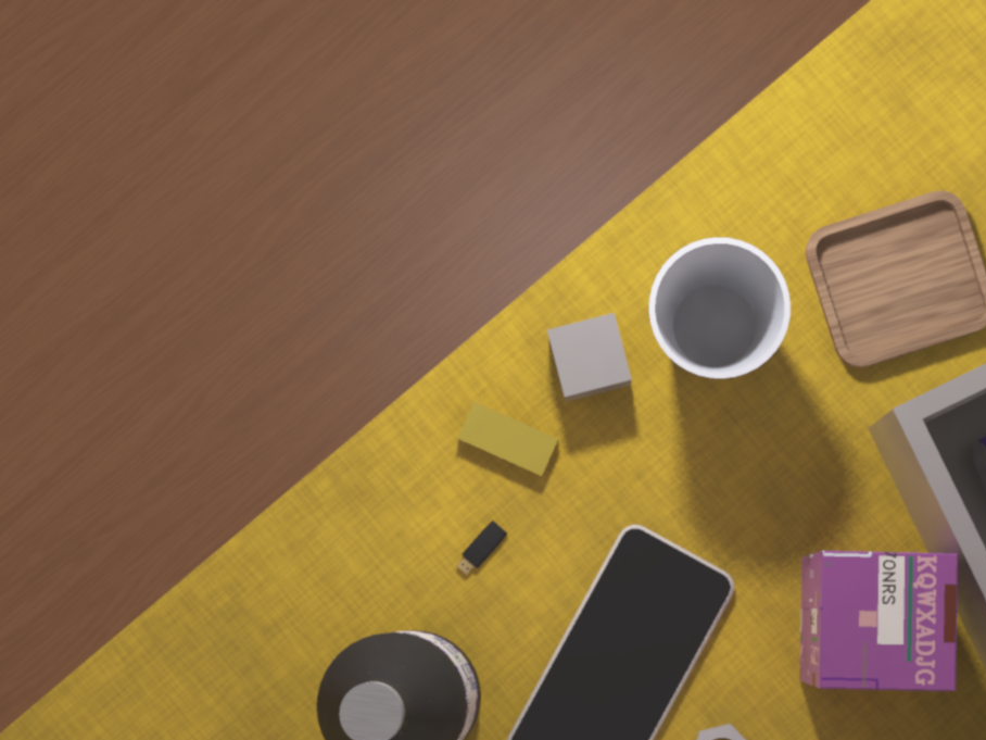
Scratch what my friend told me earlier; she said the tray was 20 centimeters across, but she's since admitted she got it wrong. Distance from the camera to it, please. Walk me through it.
Physical size ≈ 9.5 cm
Edges: (821, 304), (978, 254)
Size in pixels = √((978 - 821)² + (304 - 254)²) = 165 px
Focal length ≈ 3040 px
Depth = focal length · physical size / size in pixels = 3040 · 9.5 / 165 = 175.0 cm
